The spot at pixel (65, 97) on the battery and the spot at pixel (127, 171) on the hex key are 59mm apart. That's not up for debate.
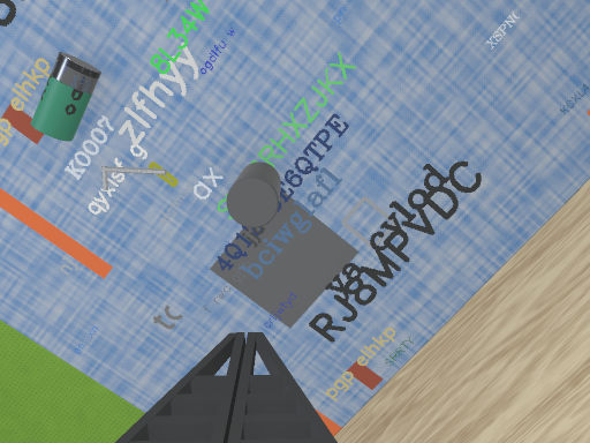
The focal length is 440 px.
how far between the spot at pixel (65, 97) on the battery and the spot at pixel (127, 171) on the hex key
It comes to 59mm.
